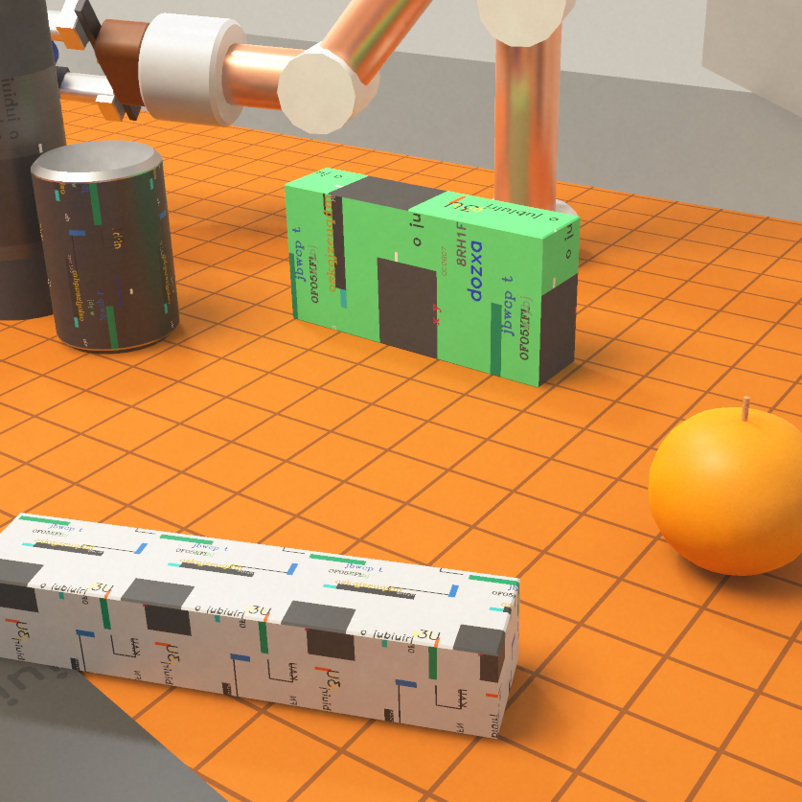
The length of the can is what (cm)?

12.5

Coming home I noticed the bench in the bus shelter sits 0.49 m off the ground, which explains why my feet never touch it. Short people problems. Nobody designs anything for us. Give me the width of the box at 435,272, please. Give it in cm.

9.3

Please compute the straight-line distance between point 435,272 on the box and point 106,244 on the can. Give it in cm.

18.5

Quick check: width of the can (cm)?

7.1

